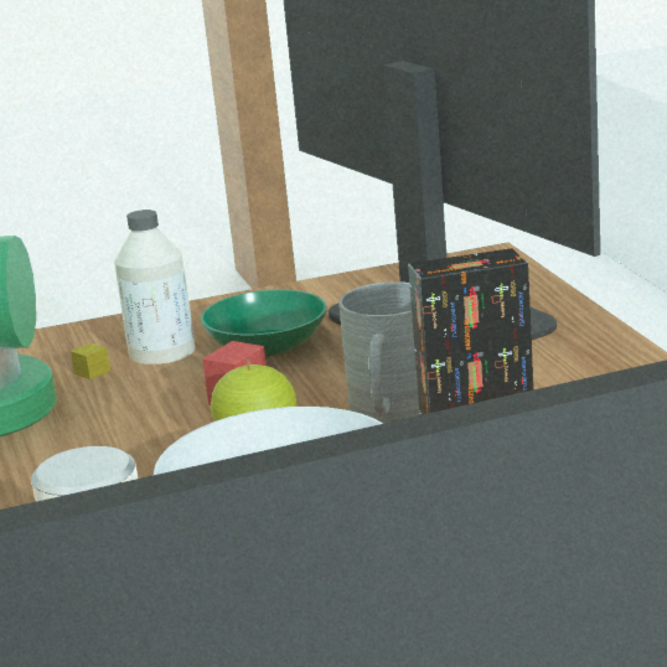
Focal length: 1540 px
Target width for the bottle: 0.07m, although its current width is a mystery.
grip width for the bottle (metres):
0.06
